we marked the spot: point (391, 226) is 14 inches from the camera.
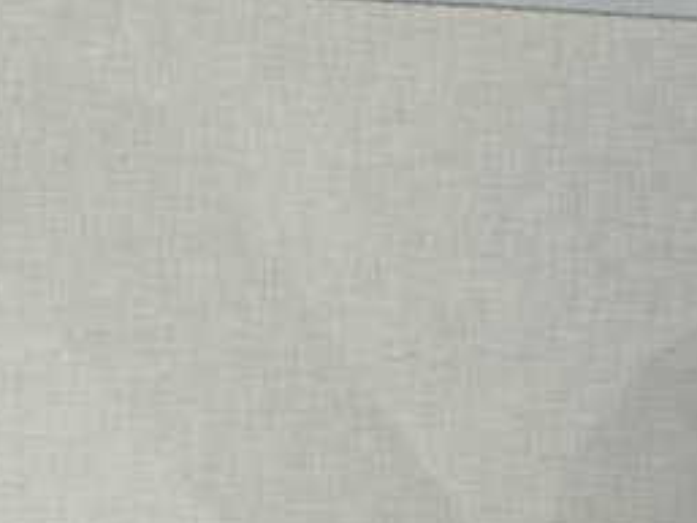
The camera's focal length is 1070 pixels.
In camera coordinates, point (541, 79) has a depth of 13.9 inches.
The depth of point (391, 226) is 14 inches.
